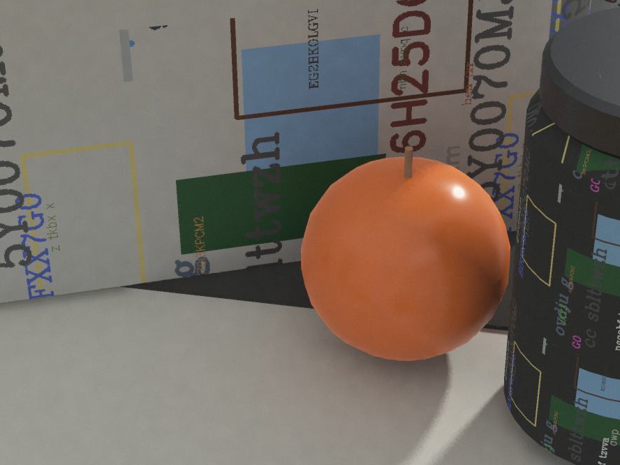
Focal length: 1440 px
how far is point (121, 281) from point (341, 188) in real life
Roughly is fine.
About 10 centimetres.
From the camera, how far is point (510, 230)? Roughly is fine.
About 53 centimetres.
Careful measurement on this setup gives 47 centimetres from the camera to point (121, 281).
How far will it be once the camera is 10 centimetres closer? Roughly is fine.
37 centimetres.
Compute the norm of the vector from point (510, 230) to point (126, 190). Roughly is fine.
About 13 centimetres.
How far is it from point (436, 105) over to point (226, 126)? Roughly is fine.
About 7 centimetres.
